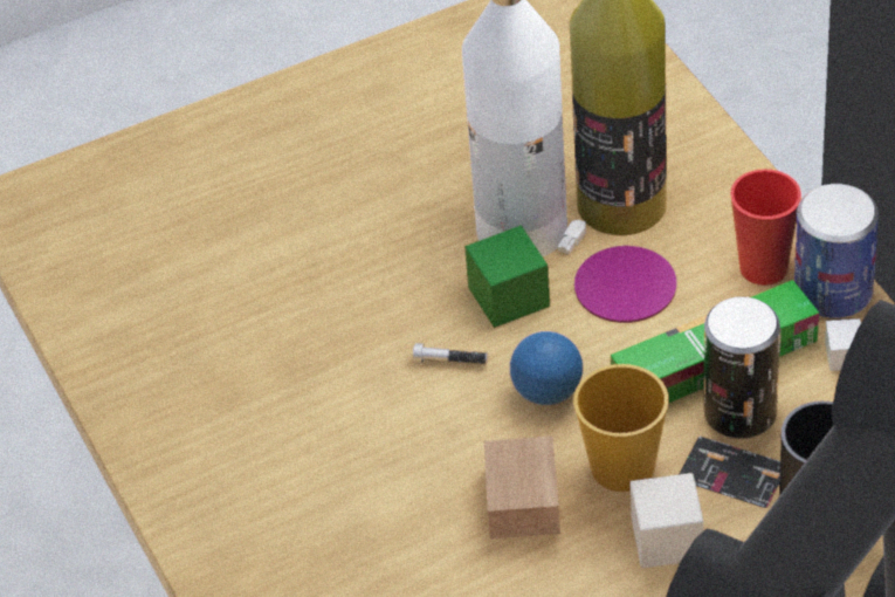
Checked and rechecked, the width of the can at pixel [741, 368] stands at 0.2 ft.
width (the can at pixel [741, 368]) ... 0.2 ft
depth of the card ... 7.3 ft
